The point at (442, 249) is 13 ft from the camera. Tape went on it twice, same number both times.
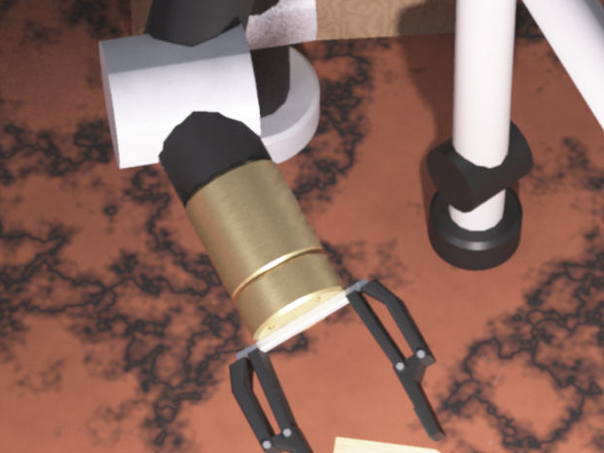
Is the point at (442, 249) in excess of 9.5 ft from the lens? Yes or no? yes
